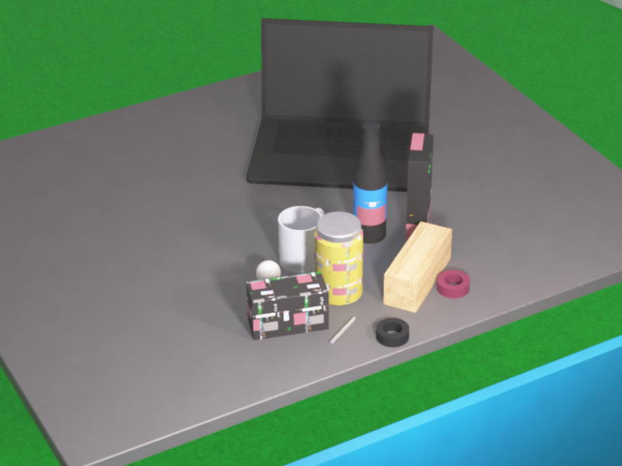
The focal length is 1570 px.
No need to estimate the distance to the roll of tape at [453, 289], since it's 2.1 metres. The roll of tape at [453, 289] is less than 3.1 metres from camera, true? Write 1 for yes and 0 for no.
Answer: 1
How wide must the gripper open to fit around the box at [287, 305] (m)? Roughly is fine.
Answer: 0.1 metres
